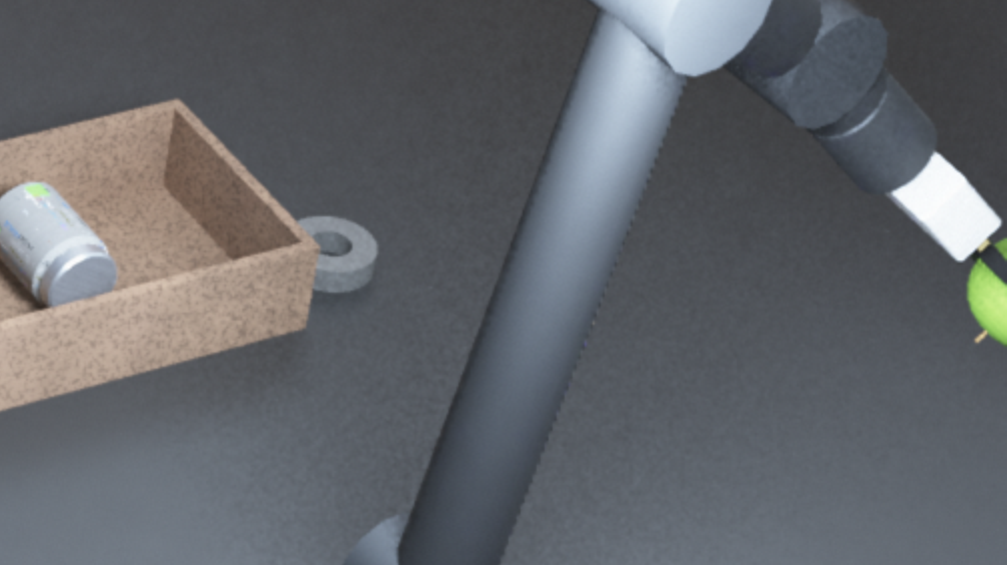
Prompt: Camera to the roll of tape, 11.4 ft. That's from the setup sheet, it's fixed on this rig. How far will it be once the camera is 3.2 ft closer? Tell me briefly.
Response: That would be 8.2 ft.

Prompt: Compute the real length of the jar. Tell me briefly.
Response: 0.3 ft.

